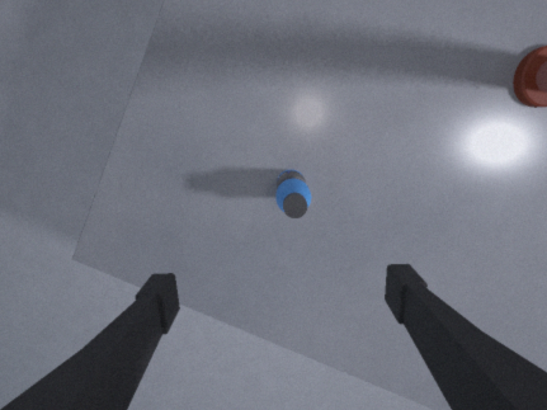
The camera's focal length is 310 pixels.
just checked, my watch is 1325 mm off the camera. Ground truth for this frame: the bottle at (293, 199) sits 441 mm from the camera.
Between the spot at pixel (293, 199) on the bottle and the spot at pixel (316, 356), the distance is 461 mm.
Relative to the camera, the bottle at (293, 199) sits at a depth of 441 mm.
